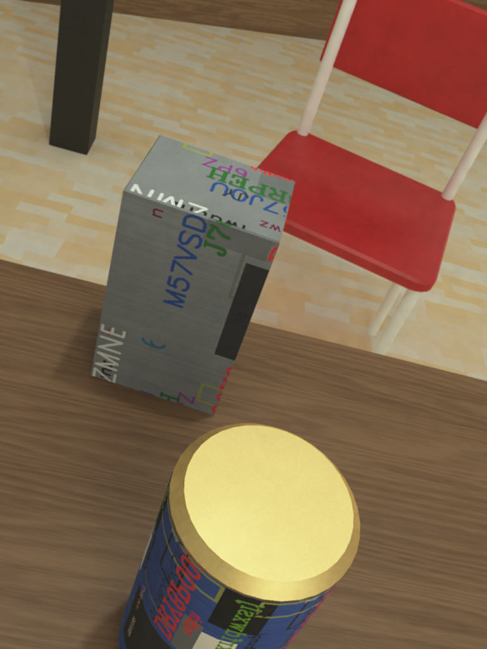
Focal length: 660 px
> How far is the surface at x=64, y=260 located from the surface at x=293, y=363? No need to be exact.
140 cm.
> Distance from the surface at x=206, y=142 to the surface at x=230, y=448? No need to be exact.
231 cm.
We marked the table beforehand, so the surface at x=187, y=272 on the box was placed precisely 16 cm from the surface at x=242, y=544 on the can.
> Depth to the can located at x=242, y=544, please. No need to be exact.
20 cm.
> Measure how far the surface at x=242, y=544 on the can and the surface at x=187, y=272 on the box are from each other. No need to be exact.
16 cm.
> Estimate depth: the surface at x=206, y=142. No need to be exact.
240 cm.
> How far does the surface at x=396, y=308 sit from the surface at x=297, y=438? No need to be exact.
114 cm.
